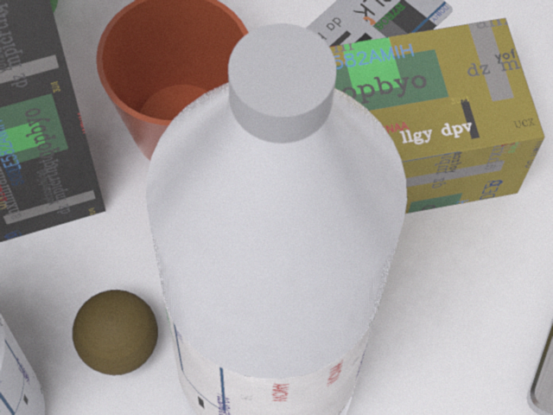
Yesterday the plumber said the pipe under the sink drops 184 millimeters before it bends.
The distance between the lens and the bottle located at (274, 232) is 370 millimeters.
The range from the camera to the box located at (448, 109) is 608 millimeters.
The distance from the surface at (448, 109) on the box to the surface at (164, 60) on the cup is 162 millimeters.
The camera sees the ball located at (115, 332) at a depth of 585 millimeters.
